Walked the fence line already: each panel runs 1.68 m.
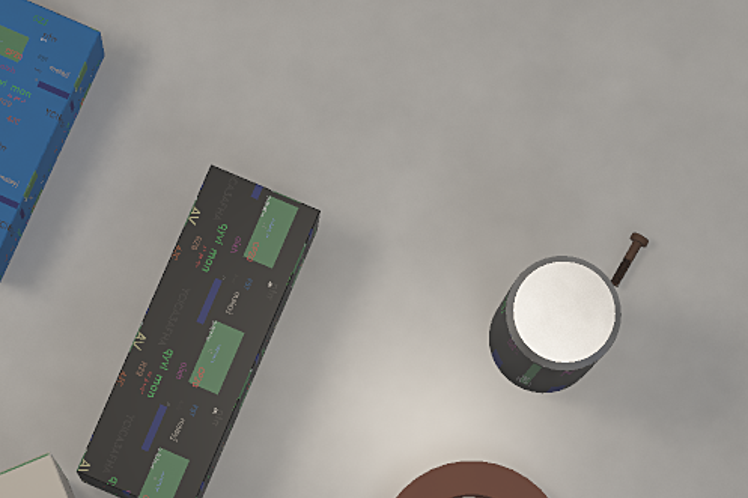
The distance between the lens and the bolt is 1.79 m.
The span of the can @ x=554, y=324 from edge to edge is 0.06 m.
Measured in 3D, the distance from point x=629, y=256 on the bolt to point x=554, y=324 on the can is 0.14 m.
